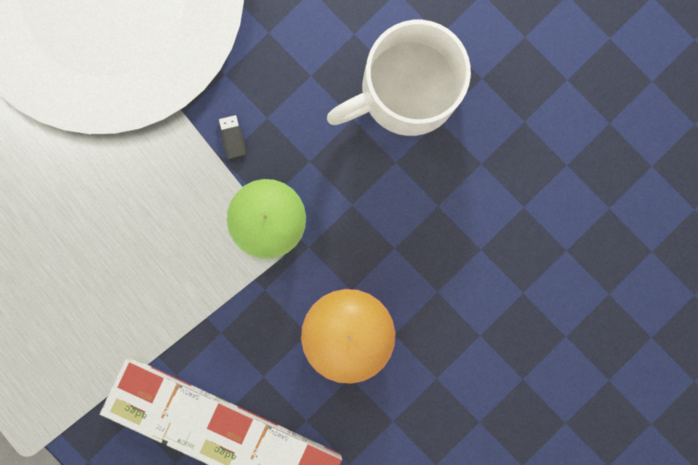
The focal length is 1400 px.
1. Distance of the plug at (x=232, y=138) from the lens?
44.6 inches
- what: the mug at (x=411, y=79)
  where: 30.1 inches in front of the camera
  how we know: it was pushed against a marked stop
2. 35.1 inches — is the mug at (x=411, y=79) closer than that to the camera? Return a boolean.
true
